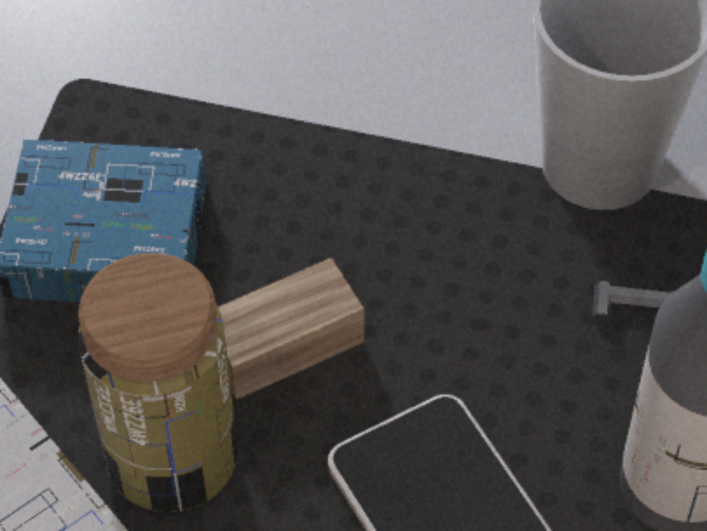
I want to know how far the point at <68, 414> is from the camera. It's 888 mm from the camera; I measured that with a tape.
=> 888 mm
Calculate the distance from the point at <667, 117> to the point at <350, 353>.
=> 184 mm
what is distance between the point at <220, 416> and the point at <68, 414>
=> 105 mm
